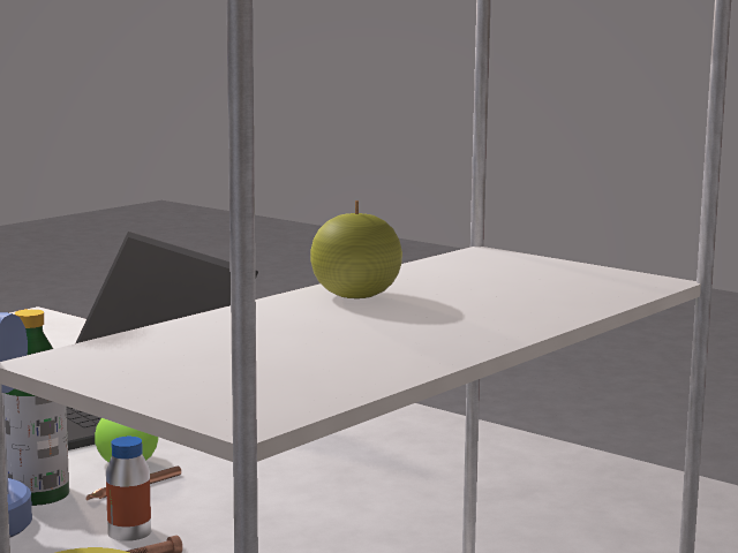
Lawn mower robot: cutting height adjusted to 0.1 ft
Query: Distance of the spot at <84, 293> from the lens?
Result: 17.6 ft
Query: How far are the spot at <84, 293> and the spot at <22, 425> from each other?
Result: 13.3 ft
